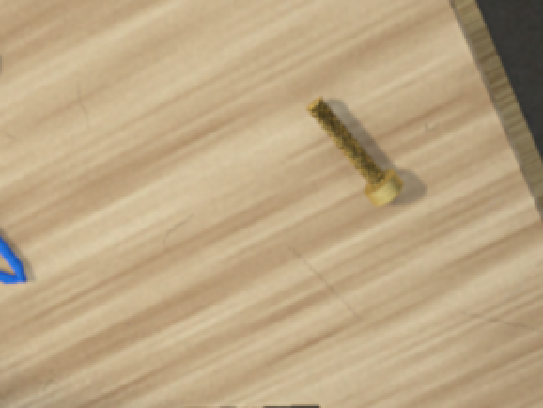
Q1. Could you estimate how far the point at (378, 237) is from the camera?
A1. 0.209 m

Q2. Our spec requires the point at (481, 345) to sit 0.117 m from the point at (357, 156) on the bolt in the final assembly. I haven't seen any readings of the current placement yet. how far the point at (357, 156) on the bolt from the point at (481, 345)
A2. 0.081 m

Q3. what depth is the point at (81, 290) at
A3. 0.208 m

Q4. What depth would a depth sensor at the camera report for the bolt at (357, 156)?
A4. 0.193 m

